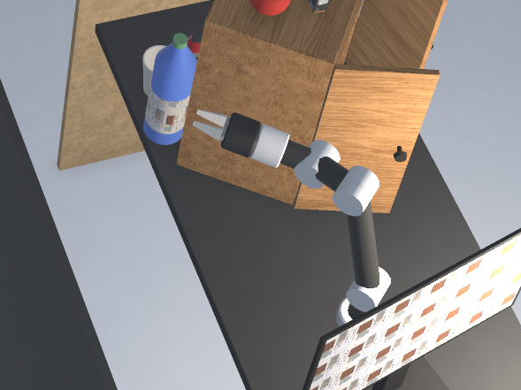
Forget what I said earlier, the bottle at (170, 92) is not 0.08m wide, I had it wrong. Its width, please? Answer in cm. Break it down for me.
Distance from the camera ≈ 390.4 cm
Endpoints: (150, 84), (190, 92)
Apparent size = √((190 − 150)² + (92 − 84)²) = 41 px
Focal length ≈ 1880 px
Real size = distance from the camera × apparent size ÷ focal length = 390.4 × 41 ÷ 1880 = 8.5 cm
